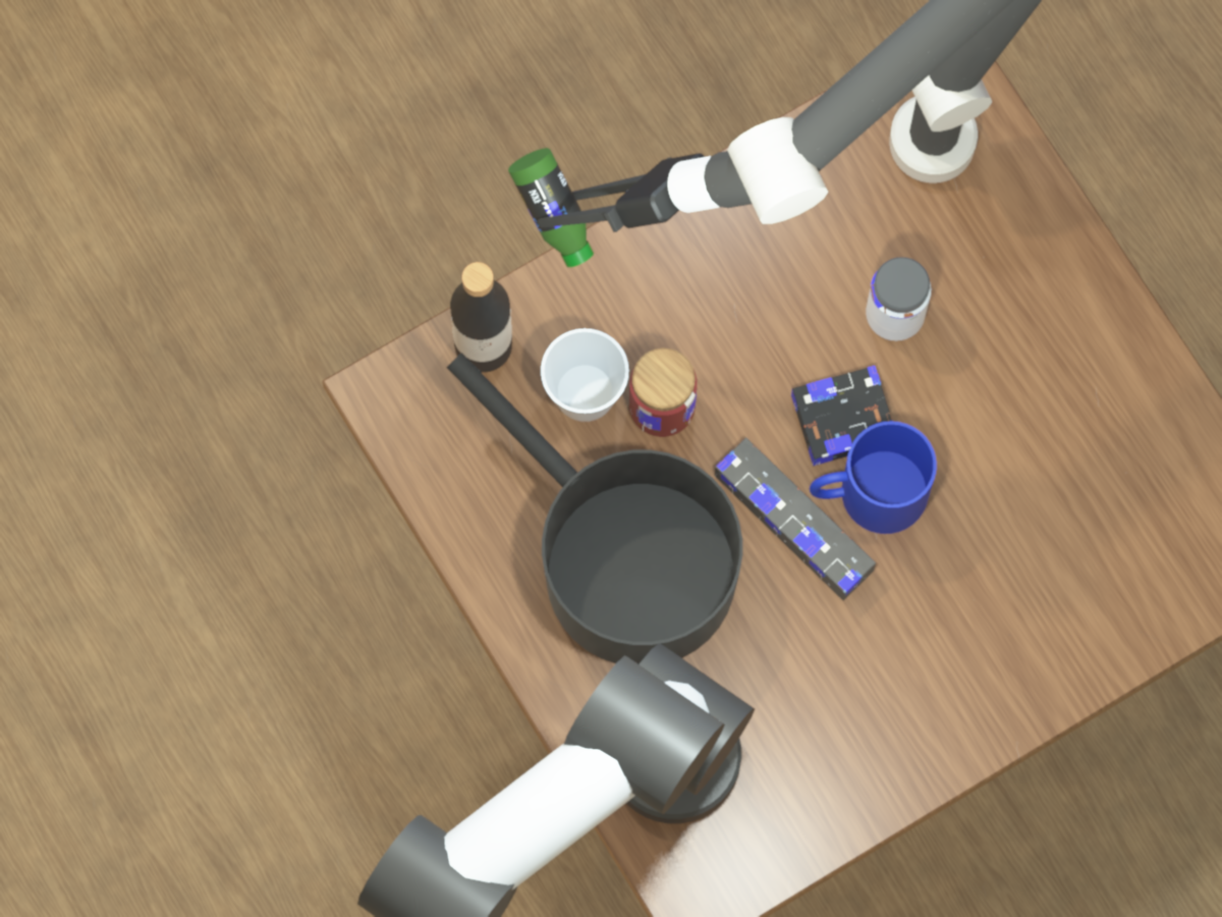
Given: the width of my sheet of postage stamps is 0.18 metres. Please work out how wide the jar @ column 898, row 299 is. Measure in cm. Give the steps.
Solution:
Distance ~ 438.9 cm
Endpoints: (870, 293), (927, 304)
Apparent span = sqrt((927 - 870)**2 + (304 - 293)**2) = 58 px
Focal length ~ 4350 px
Physical span = distance * apparent span / focal length = 438.9 * 58 / 4350 = 5.9 cm
